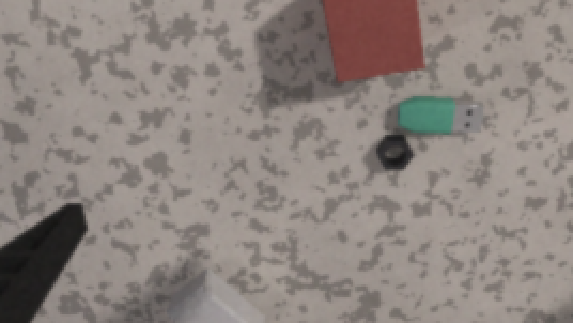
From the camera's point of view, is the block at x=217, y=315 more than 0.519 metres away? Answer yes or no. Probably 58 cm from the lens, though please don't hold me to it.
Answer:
no
